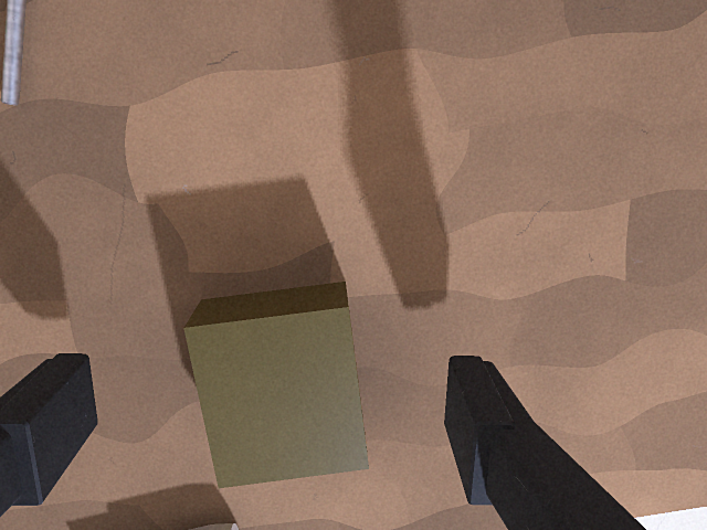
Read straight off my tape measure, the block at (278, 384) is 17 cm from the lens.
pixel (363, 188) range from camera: 17.9 cm
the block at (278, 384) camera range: 17 cm
